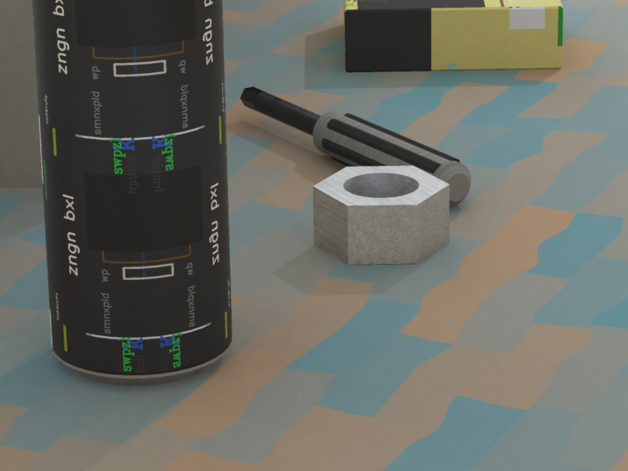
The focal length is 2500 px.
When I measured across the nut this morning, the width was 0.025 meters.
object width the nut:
0.025 meters
